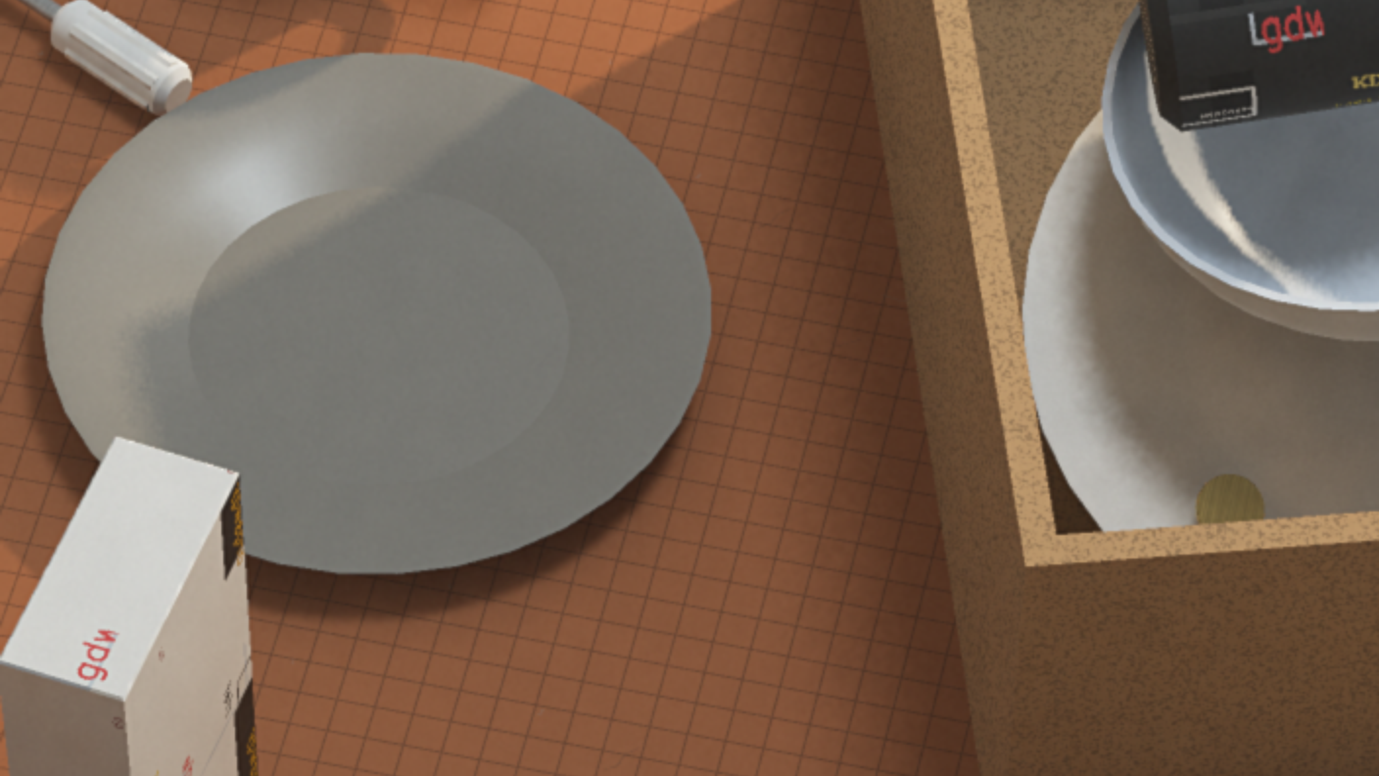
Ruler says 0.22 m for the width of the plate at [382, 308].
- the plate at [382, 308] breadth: 0.22 m
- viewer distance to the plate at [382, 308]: 2.37 m
